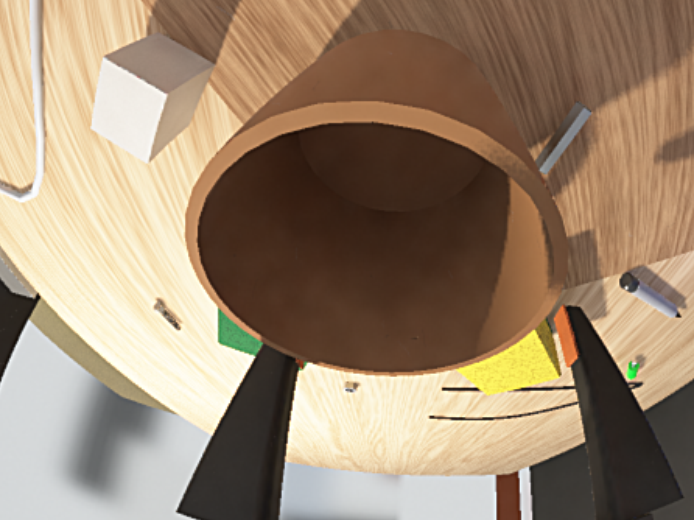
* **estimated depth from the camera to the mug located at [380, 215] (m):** 0.145
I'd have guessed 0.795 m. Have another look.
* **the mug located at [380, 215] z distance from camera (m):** 0.145
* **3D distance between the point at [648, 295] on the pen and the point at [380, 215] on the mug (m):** 0.176
